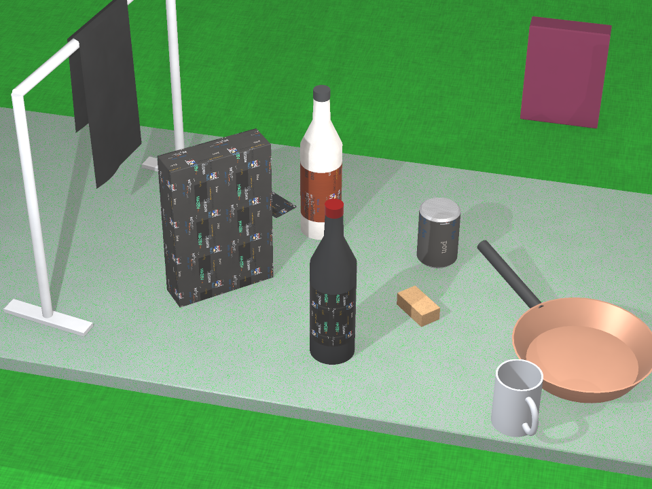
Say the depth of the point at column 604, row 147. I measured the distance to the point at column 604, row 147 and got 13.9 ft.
13.9 ft.
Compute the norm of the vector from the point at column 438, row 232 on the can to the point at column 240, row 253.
Approximately 1.1 ft.
